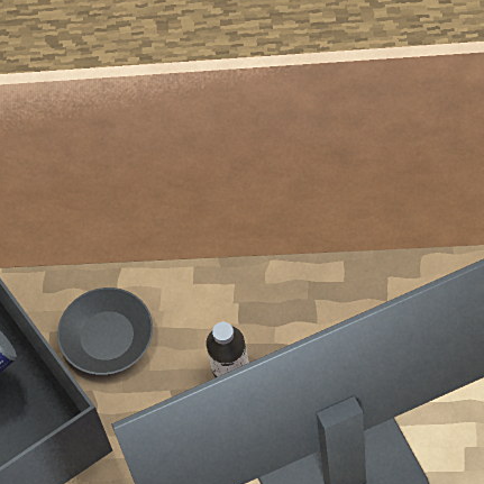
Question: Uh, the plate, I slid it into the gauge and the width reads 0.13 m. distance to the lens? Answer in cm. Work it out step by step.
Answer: Real span = 13.0 cm (given)
Endpoints: (57, 331), (152, 331)
Span in the image = 152 - 57 = 95 px
Focal length ≈ 1700 px
Depth = focal length * real span / span in the image = 1700 * 13.0 / 95 = 232.6 cm
